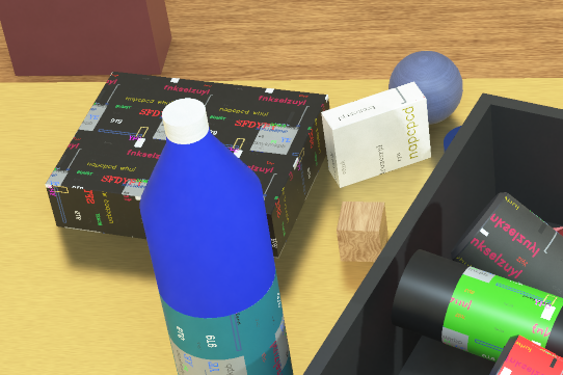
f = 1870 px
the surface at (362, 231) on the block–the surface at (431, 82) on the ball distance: 0.18 m.
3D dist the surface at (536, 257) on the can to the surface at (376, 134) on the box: 0.28 m.
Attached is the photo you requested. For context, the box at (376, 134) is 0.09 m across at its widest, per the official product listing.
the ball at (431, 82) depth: 1.61 m.
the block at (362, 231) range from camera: 1.52 m.
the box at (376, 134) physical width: 0.09 m.
